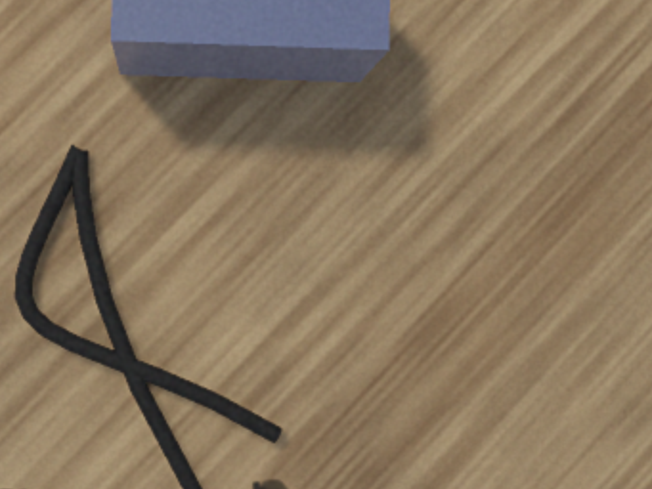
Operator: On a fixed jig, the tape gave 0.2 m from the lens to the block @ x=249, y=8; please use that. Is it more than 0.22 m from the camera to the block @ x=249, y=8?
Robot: No.
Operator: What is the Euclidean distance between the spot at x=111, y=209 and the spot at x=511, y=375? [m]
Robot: 0.12
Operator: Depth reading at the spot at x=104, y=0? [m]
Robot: 0.23
